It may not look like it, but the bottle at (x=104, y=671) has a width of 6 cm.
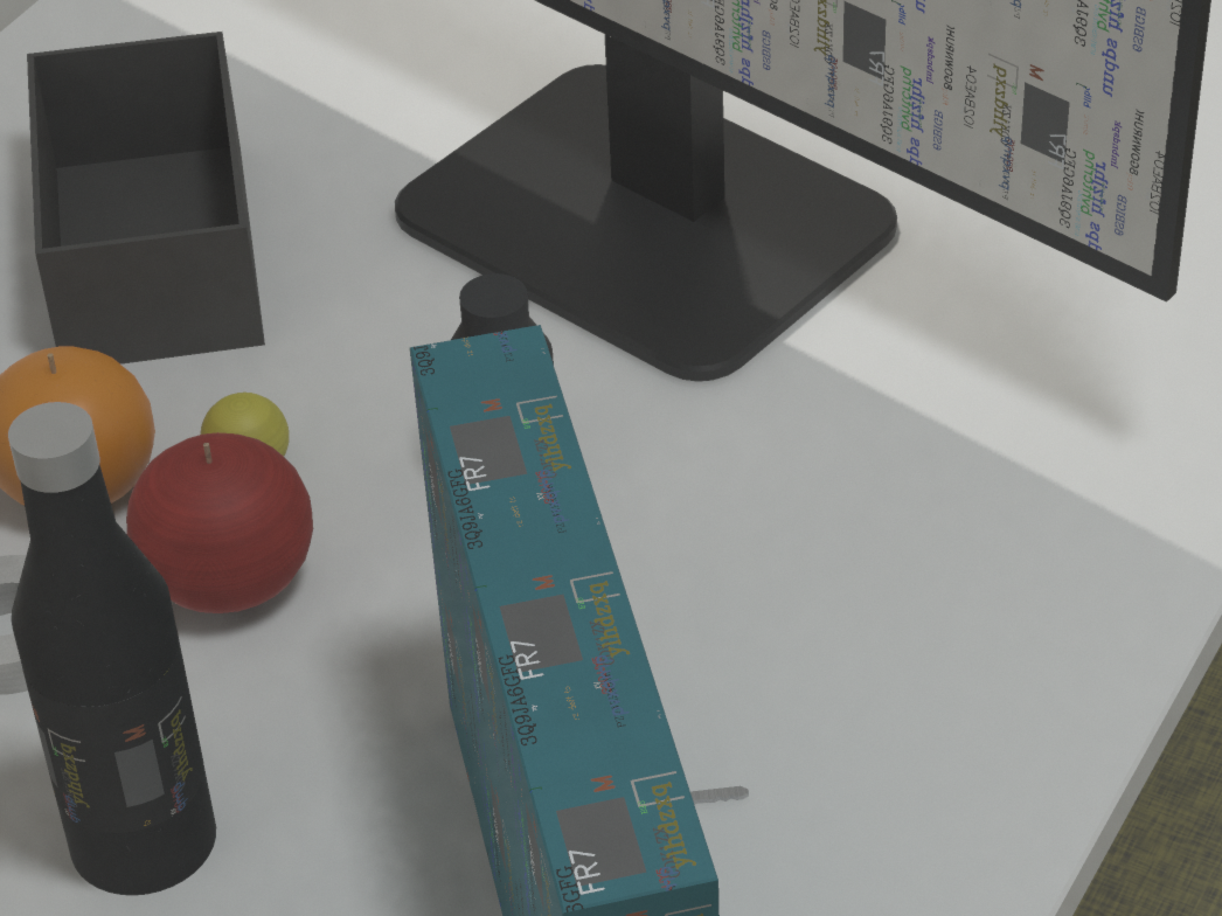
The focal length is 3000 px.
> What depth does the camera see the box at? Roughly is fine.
106 cm
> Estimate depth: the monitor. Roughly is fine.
155 cm
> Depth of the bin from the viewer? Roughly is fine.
159 cm
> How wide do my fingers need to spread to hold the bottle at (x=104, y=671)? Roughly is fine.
6 cm
